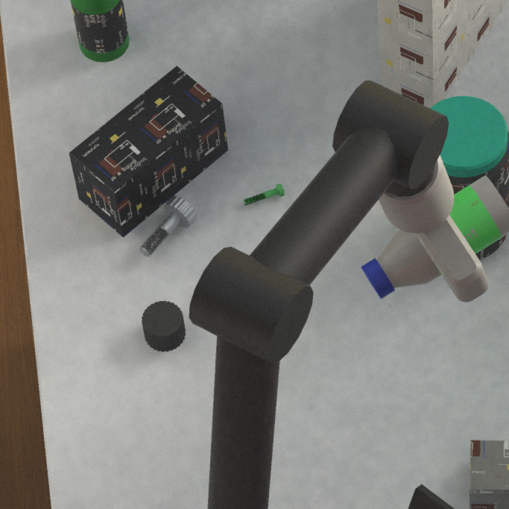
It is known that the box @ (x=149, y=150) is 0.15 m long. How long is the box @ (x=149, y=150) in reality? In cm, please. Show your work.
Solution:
Physical size = 15.0 cm (from the question)
Answer: 15.0 cm
